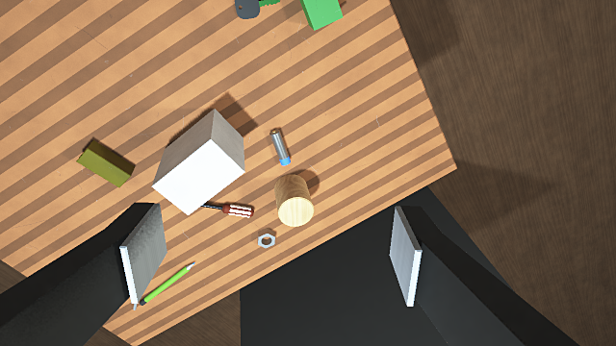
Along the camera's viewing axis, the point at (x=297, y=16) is 0.439m out.
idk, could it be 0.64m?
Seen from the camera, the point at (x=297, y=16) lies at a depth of 0.439m.
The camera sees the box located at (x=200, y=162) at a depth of 0.409m.
